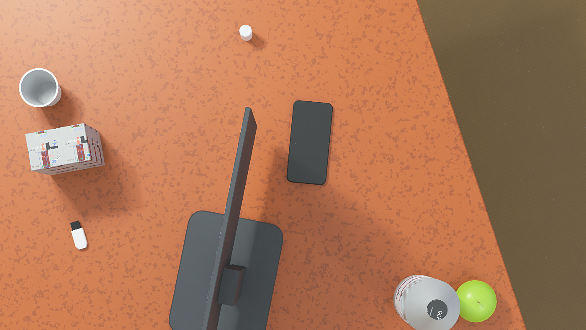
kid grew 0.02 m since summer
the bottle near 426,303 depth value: 2.03 m.
